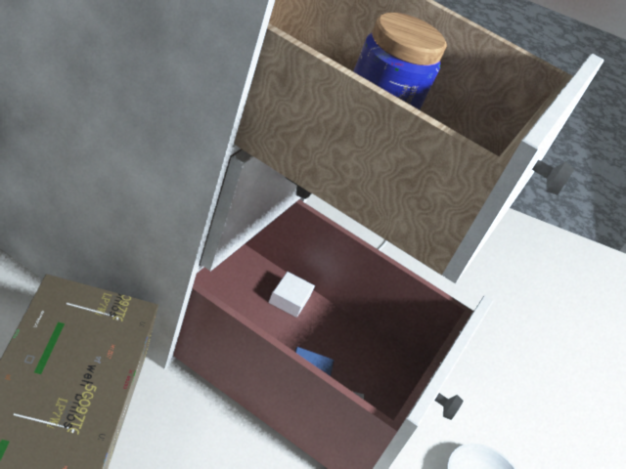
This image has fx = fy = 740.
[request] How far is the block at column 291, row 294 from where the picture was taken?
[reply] 34.1 in
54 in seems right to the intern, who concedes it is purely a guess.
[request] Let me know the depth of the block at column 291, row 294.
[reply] 34.1 in
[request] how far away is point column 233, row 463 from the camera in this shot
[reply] 28.2 in
